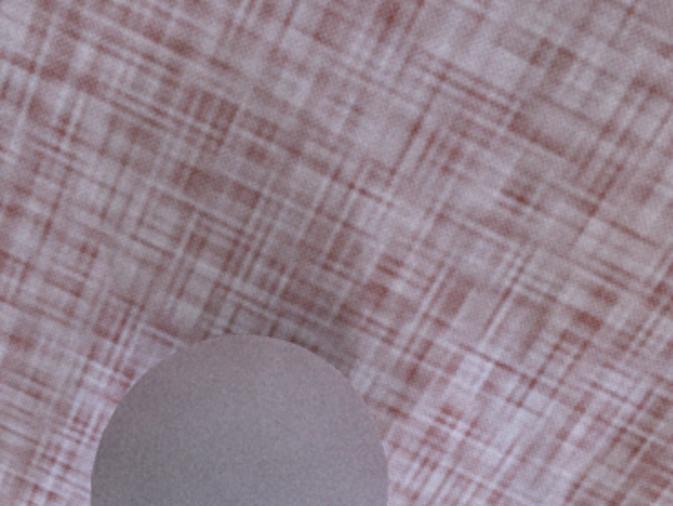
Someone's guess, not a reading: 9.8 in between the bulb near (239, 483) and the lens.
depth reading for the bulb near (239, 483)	2.6 in.
